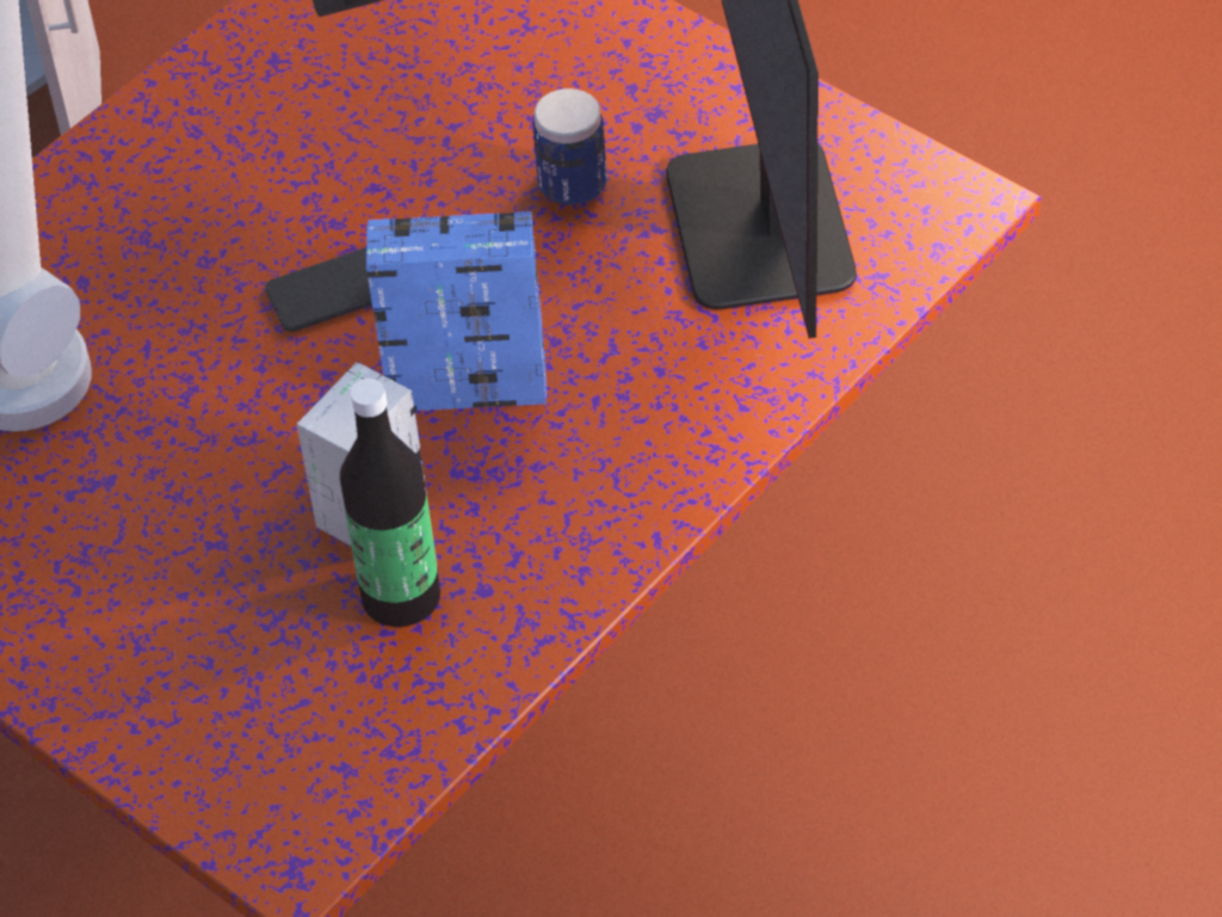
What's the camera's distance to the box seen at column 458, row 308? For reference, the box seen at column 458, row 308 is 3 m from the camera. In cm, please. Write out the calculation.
Depth = 300.0 cm, as given
So the depth is 300.0 cm.
